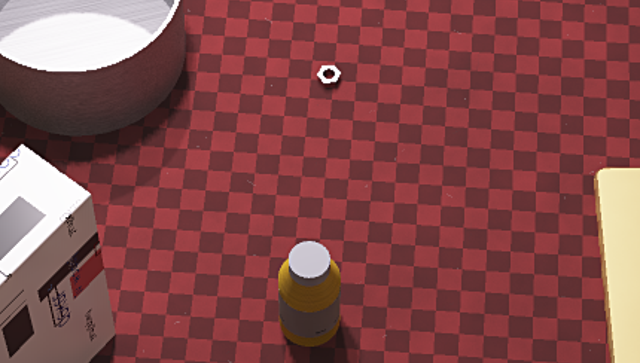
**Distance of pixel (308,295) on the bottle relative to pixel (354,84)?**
Approximately 0.25 m

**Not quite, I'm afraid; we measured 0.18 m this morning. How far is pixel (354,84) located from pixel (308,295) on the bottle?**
0.18 m

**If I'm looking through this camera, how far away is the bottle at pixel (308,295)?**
Approximately 1.11 m

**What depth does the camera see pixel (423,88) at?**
Approximately 1.24 m

